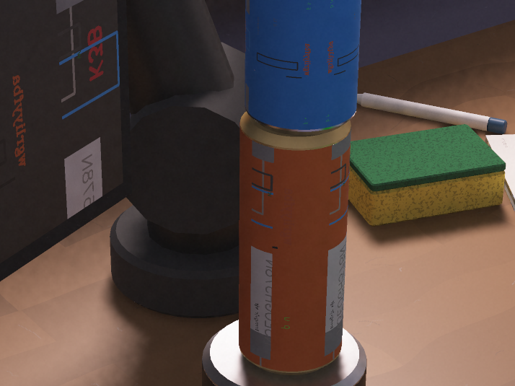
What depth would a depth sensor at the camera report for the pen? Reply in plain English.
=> Roughly 139.6 cm from the viewpoint.
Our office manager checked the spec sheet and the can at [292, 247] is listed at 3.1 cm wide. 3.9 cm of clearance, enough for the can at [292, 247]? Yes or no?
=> Yes
